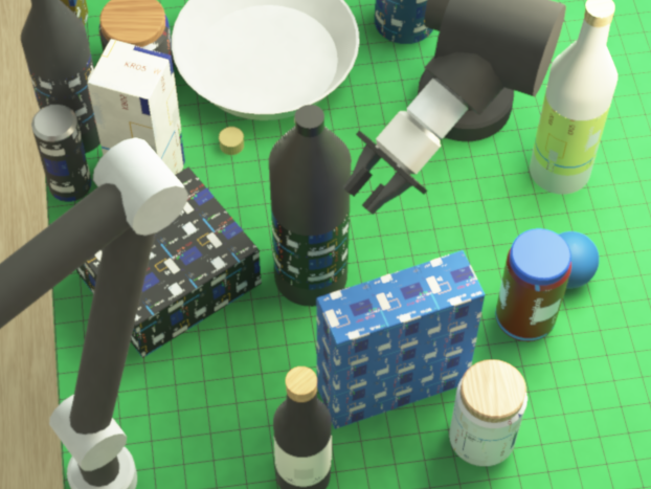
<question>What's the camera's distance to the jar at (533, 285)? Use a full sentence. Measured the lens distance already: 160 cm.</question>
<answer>The jar at (533, 285) is at a depth of 160 cm.</answer>
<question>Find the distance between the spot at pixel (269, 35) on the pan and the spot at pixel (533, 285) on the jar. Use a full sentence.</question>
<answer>Taking depth into account, the spot at pixel (269, 35) on the pan and the spot at pixel (533, 285) on the jar are 56.4 cm apart.</answer>
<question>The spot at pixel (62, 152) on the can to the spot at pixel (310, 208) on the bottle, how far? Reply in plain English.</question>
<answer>Straight-line distance, the spot at pixel (62, 152) on the can to the spot at pixel (310, 208) on the bottle: 34.5 cm.</answer>
